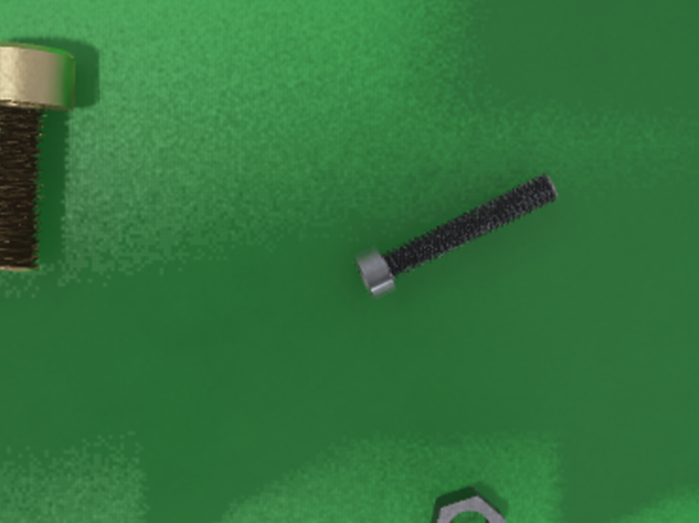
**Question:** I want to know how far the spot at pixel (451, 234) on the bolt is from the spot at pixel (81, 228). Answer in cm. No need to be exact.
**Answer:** 7

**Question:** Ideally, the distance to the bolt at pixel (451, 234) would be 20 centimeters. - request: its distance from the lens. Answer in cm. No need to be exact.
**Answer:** 18

